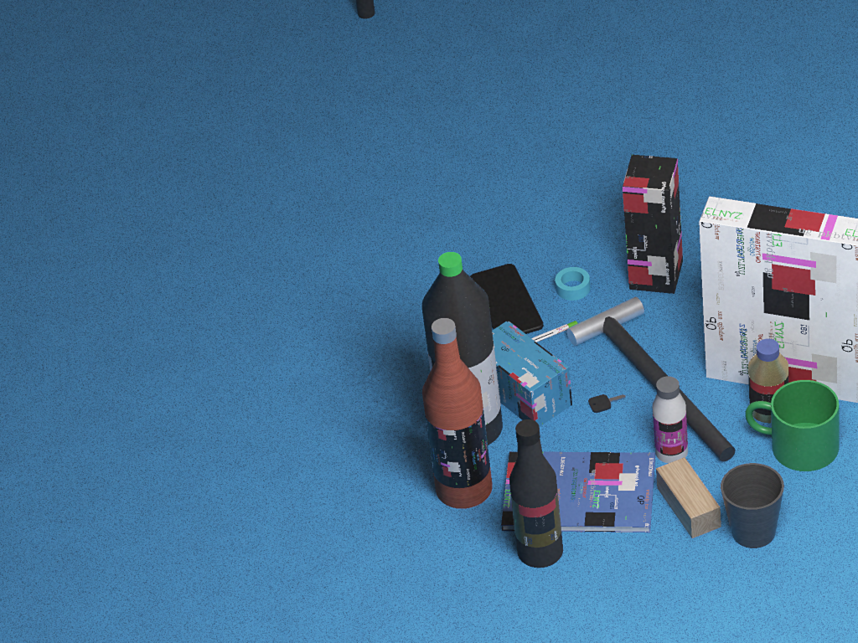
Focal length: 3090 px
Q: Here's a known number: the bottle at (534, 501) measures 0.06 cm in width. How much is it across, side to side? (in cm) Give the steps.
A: 0.06 cm can't be right, so I'll go by the picture.
Depth ≈ 391.9 cm
Edge pixels: (511, 495), (557, 491)
Apparent size = √((557 − 511)² + (495 − 491)²) = 46 px
True size = depth × apparent size ÷ focal length = 391.9 × 46 ÷ 3090 = 5.8 cm
